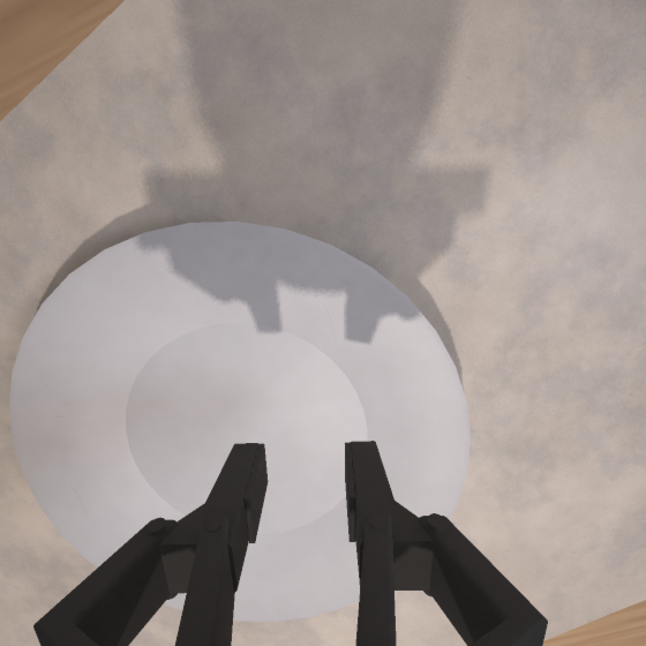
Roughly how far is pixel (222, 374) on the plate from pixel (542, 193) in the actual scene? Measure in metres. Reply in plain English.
Measured point to point, pixel (222, 374) on the plate and pixel (542, 193) are 0.184 meters apart.

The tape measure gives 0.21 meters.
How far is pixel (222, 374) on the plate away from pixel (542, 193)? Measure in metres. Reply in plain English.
The distance from pixel (222, 374) on the plate to pixel (542, 193) is 0.21 meters.

